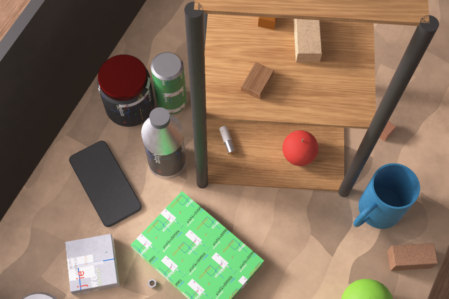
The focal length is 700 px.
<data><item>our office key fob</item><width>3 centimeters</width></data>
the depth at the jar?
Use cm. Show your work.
Physical size: about 8.4 cm
Opposite edges: (101, 98), (150, 82)
Size in pixels = sqrt((150 - 101)^2 + (98 - 82)^2) = 52 px
Depth = focal length * physical size / size in pixels = 700 * 8.4 / 52 = 113.1 cm
